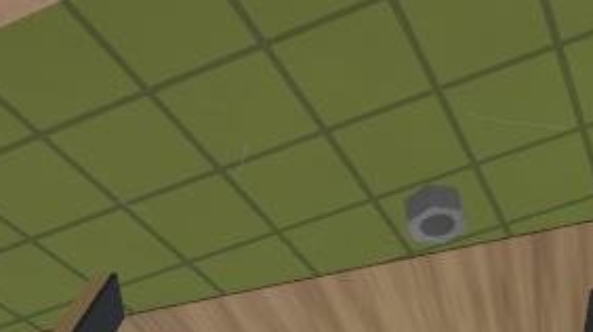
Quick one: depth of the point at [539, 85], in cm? Roughly 19.2cm
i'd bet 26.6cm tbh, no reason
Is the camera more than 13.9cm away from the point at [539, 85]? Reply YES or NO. YES
